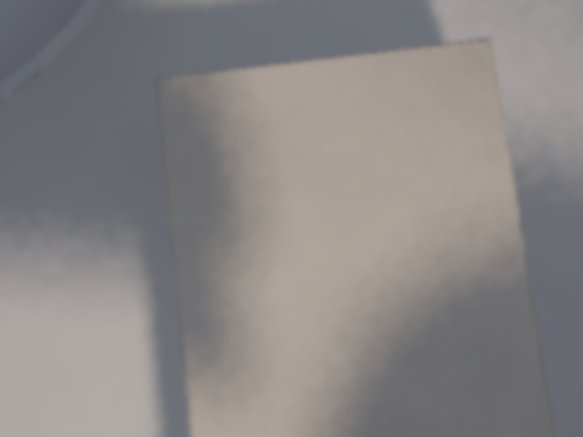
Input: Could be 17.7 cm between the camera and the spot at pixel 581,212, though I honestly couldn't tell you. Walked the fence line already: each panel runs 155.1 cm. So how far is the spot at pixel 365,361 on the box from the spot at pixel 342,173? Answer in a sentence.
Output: It's about 3.9 cm.
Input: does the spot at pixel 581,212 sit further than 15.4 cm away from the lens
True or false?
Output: True
